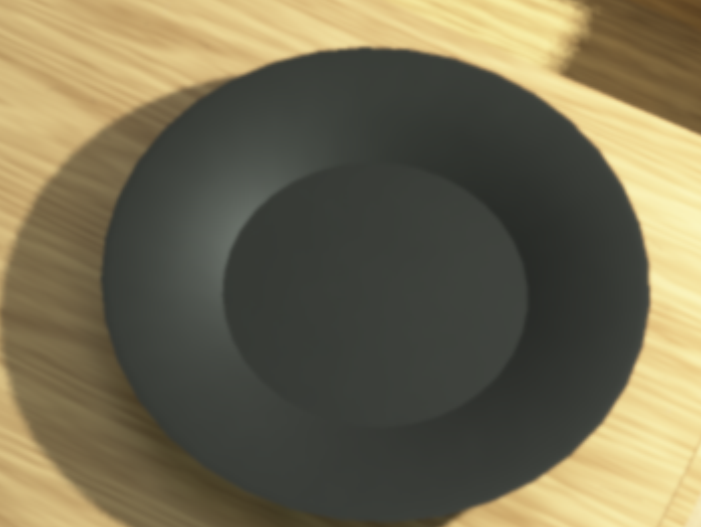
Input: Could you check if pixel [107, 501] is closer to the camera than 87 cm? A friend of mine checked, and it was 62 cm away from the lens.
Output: Yes
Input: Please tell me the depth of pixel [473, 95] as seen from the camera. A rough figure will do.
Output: The camera is 67 cm from pixel [473, 95].
